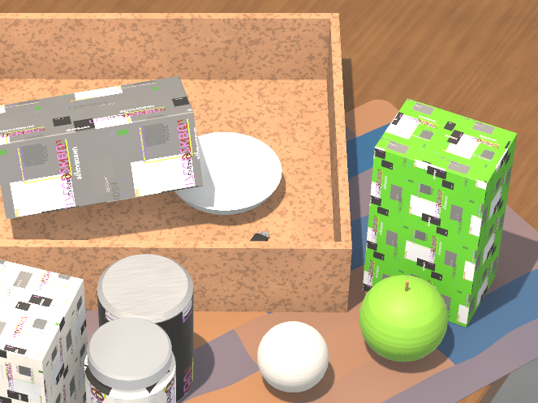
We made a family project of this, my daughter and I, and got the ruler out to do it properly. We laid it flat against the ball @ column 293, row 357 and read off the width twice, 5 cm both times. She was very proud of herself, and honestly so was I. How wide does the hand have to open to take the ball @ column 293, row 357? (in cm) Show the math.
Real size = 5.0 cm (given)
So the width is 5.0 cm.
